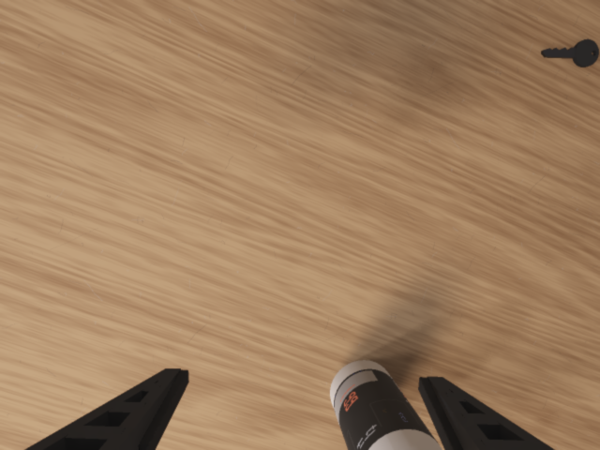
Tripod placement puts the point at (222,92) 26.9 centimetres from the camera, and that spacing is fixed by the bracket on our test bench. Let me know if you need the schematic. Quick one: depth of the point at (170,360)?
28.4 centimetres
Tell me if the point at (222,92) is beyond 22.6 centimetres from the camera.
yes
